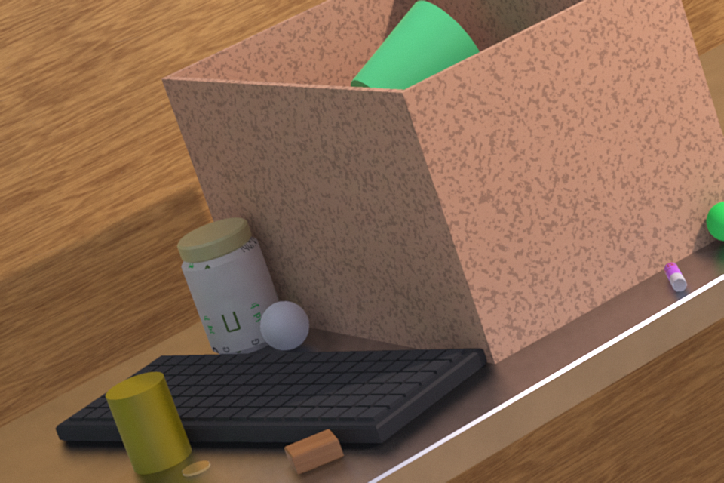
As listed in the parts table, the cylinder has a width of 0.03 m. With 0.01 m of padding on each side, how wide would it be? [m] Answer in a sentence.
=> It works out to 0.05 m.
